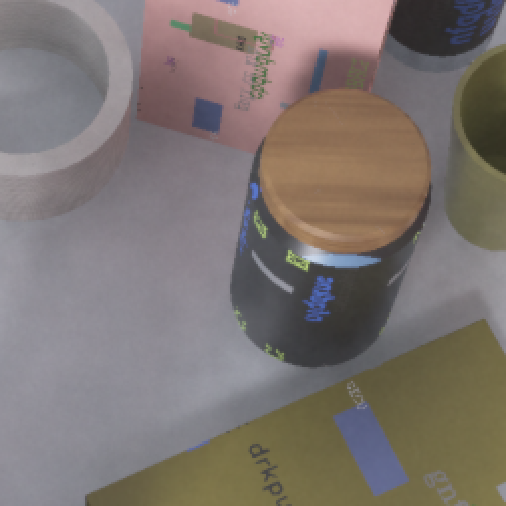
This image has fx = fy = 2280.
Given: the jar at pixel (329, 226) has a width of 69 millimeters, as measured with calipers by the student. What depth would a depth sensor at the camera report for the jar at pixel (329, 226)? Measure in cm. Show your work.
Actual span = 6.9 cm (your figure)
Opposite edges: (246, 200), (413, 255)
Span in the image = √((413 - 246)² + (255 - 200)²) = 176 px
Depth = focal length × actual span / span in the image = 2280 × 6.9 / 176 = 89.4 cm
